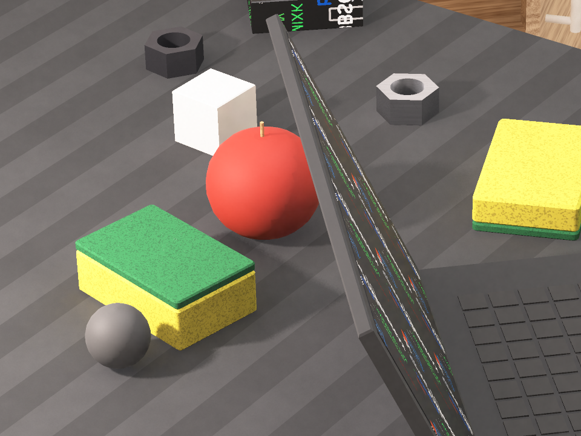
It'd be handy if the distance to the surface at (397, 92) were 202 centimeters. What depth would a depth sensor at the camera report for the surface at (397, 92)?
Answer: 180 centimeters
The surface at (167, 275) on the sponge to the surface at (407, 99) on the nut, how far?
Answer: 29 centimeters
